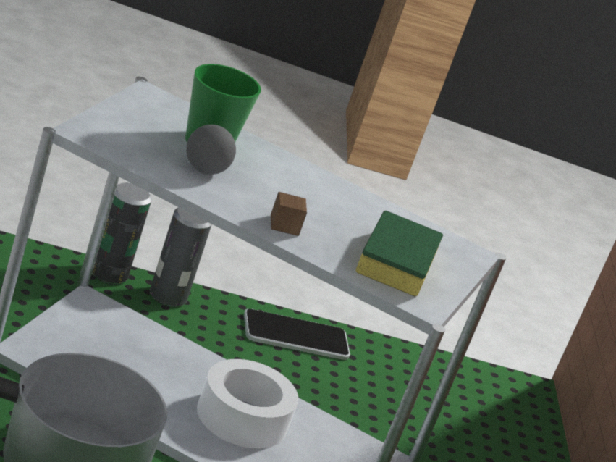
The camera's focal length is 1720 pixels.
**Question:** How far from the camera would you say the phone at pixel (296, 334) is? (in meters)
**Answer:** Around 2.34 m

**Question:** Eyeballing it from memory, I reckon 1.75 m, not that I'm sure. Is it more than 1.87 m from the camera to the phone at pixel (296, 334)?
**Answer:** Yes

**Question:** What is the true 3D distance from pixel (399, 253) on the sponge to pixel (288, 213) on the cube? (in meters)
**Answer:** Around 0.13 m

